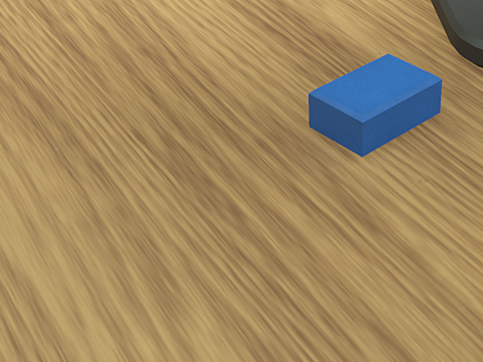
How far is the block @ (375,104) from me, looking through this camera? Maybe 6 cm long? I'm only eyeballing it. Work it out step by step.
Actual size ≈ 3.8 cm
Edges: (319, 132), (434, 75)
Size in pixels = √((434 - 319)² + (132 - 75)²) = 128 px
Focal length ≈ 970 px
Distance from the camera = focal length × actual size / size in pixels = 970 × 3.8 / 128 = 28.8 cm
